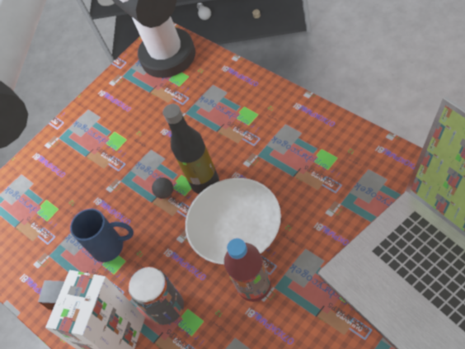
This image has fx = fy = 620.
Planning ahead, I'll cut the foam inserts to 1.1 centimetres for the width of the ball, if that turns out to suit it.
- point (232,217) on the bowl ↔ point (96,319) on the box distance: 34.1 centimetres
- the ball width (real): 4.1 centimetres
